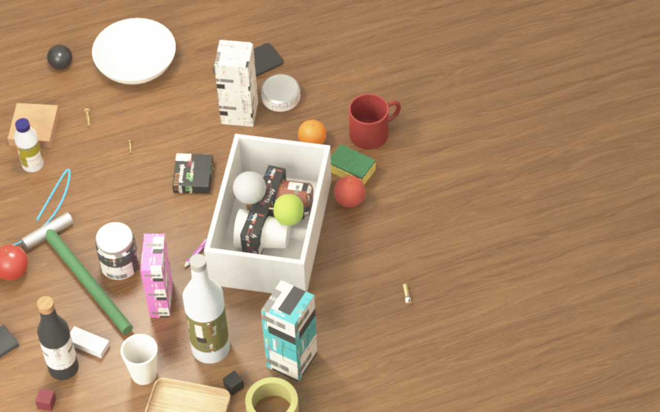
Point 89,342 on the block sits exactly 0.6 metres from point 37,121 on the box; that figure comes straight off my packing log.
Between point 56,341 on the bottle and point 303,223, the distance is 0.6 metres.
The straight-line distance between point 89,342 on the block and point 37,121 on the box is 0.6 metres.
